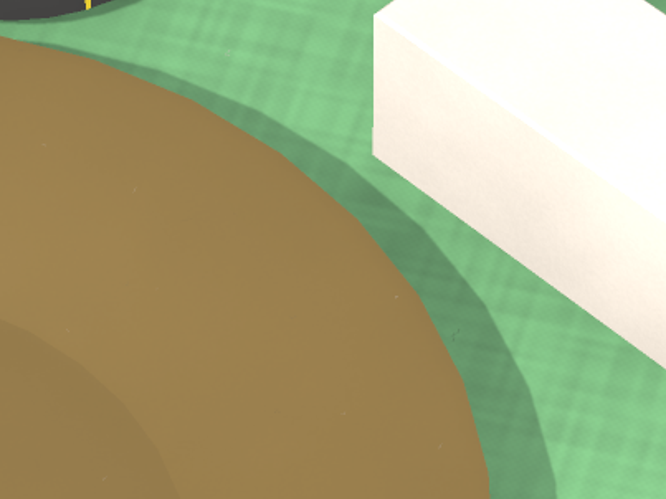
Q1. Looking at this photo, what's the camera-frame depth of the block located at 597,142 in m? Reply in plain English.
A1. It's 0.87 meters away.

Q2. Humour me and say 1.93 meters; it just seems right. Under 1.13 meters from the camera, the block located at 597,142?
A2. Yes.

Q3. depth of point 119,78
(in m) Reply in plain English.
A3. 0.91 meters, roughly.

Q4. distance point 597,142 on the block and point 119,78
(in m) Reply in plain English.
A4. They're about 0.09 meters apart.

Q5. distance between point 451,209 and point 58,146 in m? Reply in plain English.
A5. It comes to 0.07 meters.

